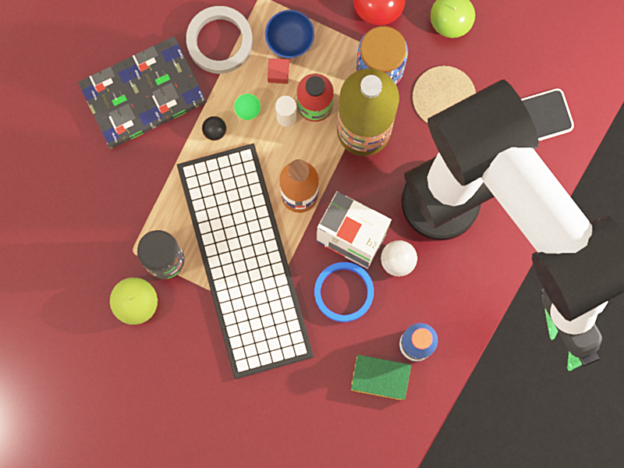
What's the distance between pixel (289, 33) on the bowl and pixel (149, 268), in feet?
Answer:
1.5 feet
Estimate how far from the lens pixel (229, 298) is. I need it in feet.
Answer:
8.1 feet
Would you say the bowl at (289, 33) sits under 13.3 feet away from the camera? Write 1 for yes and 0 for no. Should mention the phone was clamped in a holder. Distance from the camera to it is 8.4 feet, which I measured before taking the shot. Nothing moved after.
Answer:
1
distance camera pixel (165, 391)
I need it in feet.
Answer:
8.2 feet
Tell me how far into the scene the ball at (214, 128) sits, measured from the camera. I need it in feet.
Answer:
8.2 feet
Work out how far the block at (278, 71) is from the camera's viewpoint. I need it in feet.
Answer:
8.3 feet
